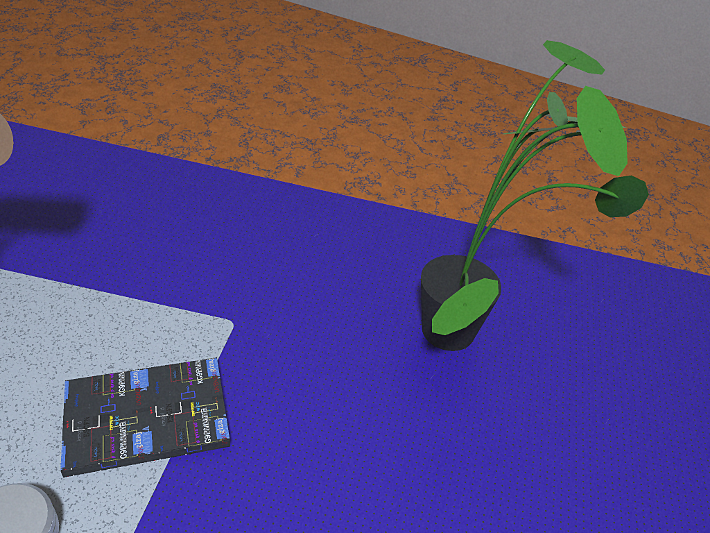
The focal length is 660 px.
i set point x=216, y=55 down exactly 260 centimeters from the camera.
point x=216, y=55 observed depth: 260 centimeters.
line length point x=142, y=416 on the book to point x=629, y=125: 232 centimeters.
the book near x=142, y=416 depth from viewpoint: 59 centimeters.
